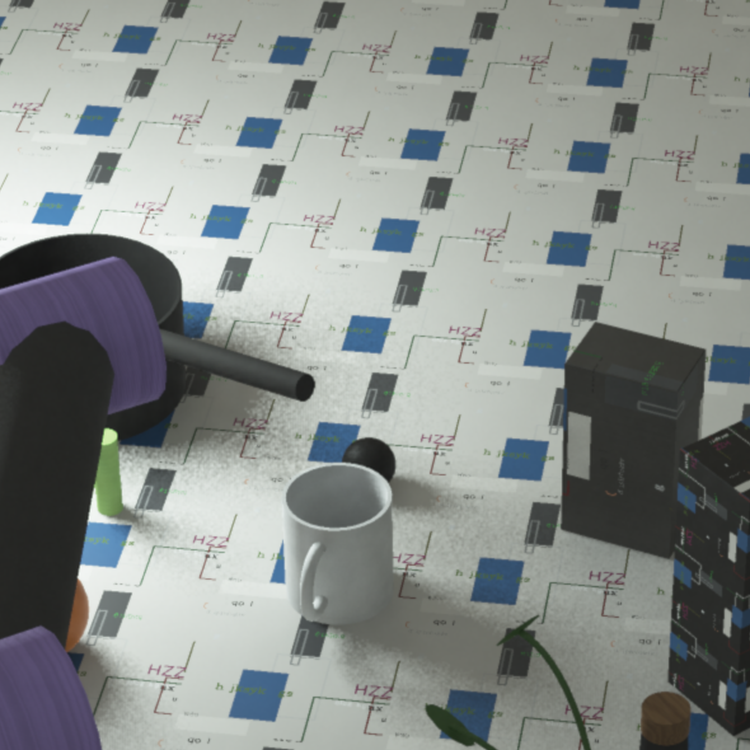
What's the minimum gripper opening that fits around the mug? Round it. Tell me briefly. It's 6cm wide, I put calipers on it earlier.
Using the given value, 6cm.
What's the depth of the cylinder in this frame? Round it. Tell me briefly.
Depth: 178cm.
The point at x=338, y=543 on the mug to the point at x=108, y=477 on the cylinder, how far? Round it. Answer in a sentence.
I get 17cm.
